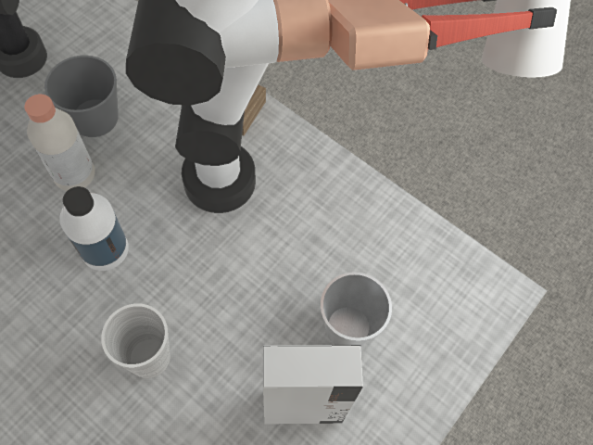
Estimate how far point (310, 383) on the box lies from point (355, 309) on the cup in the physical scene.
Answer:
23.5 centimeters
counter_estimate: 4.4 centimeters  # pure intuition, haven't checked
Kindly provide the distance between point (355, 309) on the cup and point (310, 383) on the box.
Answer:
23.5 centimeters
